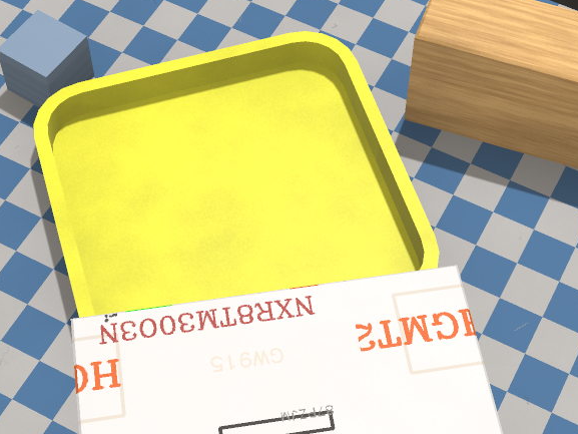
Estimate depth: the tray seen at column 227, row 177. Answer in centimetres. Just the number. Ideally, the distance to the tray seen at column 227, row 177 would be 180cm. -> 52.5
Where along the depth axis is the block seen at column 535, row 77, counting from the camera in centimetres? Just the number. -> 49.4
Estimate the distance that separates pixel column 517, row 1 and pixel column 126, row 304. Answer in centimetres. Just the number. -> 19.2
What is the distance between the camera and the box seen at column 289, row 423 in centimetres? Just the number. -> 39
